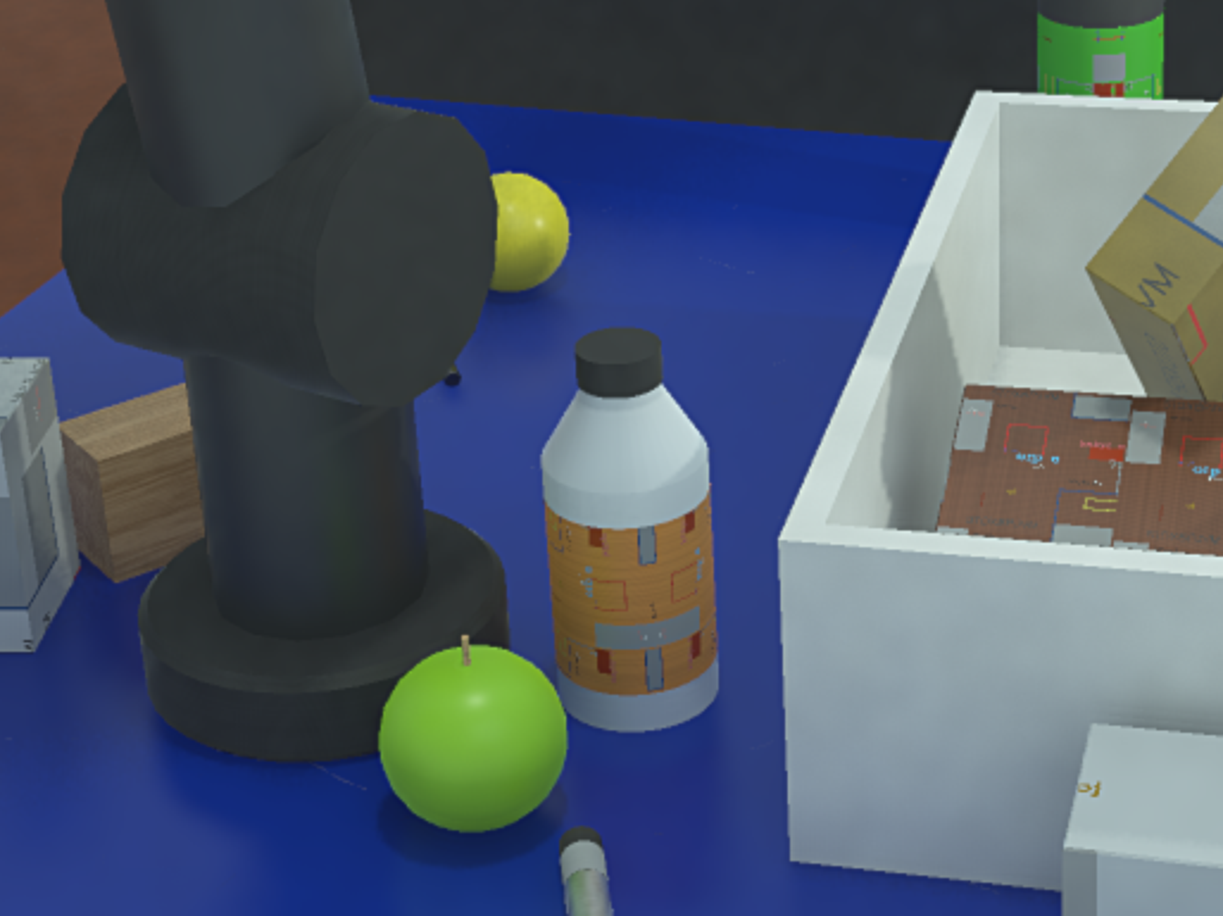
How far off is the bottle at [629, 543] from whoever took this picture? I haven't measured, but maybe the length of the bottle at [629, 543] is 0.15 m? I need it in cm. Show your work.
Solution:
Actual size ≈ 14.4 cm
Edges: (616, 327), (641, 728)
Size in the image = √((641 - 616)² + (728 - 327)²) = 402 px
Focal length ≈ 2790 px
Distance from the camera = focal length × actual size / size in the image = 2790 × 14.4 / 402 = 99.9 cm
